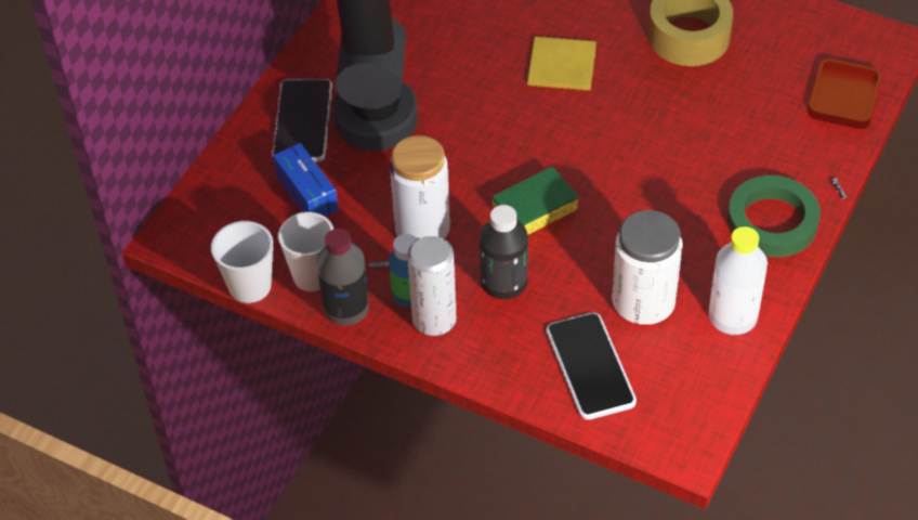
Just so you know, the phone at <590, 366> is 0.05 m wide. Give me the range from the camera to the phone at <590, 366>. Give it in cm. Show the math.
Physical span: about 5.0 cm (from the question)
Edges: (565, 375), (616, 355)
Span in pixels = sqrt((616 - 565)^2 + (375 - 355)^2) = 55 px
Focal length: about 1810 px
Depth = focal length * physical span / span in pixels = 1810 * 5.0 / 55 = 164.5 cm
